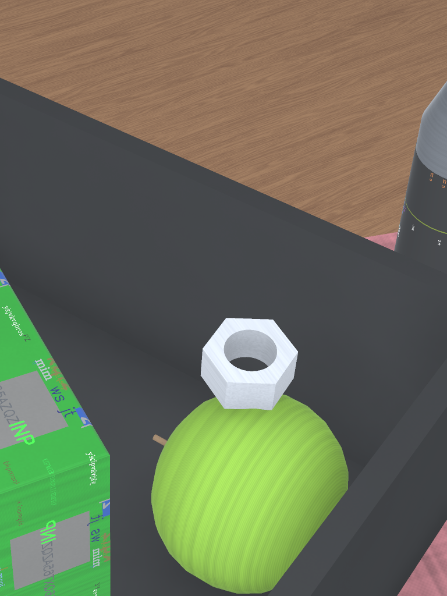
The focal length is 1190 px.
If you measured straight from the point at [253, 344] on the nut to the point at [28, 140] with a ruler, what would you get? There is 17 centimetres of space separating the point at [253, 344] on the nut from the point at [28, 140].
17 centimetres
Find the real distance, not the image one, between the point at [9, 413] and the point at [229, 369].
14.8 centimetres
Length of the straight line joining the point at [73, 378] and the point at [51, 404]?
26.5 centimetres
